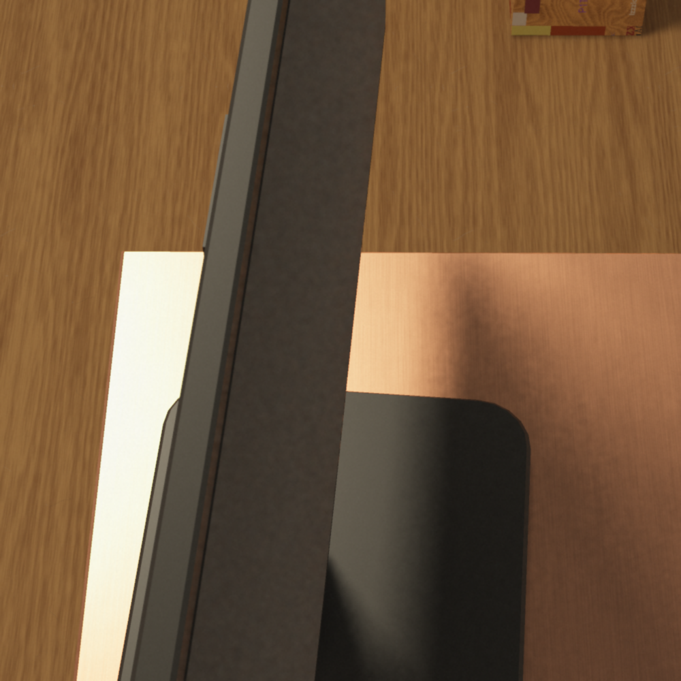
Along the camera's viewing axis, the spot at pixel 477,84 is 221cm out.
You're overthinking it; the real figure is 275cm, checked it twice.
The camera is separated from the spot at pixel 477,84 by 275cm.
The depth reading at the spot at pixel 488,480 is 102cm.
